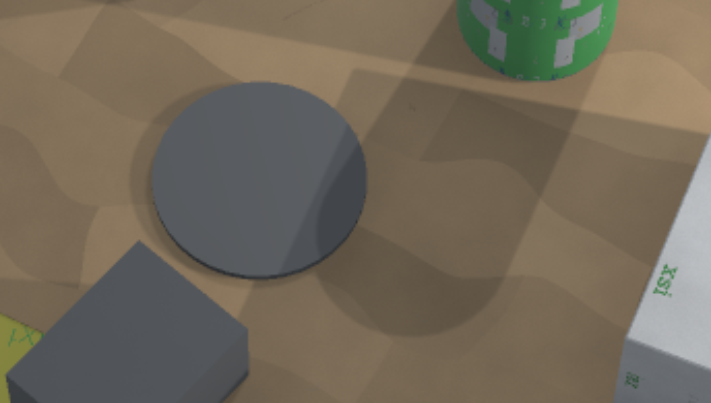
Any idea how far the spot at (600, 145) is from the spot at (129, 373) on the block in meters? ~0.23 m.
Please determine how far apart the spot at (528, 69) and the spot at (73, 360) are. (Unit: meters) ~0.23 m.
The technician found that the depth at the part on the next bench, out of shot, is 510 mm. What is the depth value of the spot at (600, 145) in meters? ~1.6 m.
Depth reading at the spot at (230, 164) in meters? ~1.59 m.
